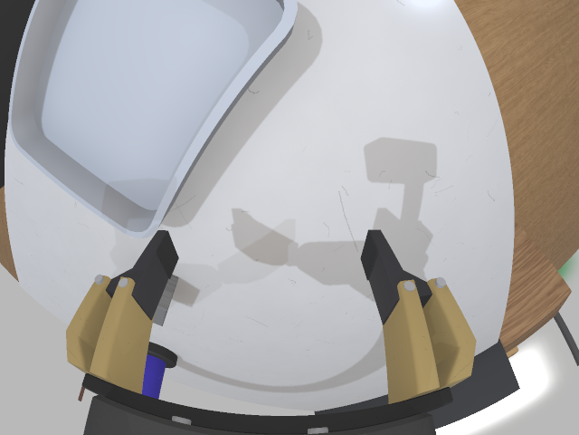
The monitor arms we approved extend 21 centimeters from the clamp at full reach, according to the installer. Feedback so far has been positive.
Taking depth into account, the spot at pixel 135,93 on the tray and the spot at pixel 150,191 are 7 centimeters apart.
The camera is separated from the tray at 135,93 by 11 centimeters.
